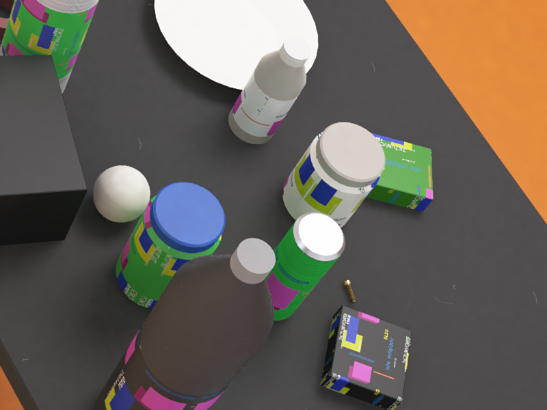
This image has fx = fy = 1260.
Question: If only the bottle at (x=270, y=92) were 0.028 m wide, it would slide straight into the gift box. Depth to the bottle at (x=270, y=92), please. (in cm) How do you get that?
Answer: True size ≈ 5.3 cm
Edges: (251, 76), (293, 102)
Apparent size = sqrt((293 - 251)^2 + (102 - 76)^2) = 49 px
Depth = focal length * true size / apparent size = 1260 * 5.3 / 49 = 136.3 cm
